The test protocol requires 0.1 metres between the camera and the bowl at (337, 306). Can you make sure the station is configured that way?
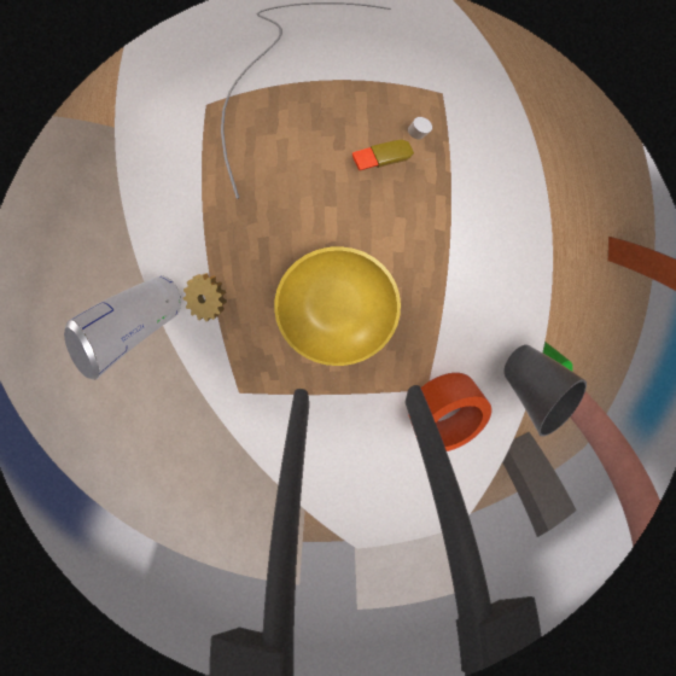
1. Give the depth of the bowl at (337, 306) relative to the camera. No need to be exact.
0.21 metres
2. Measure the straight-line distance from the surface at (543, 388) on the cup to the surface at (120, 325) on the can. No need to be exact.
0.41 metres
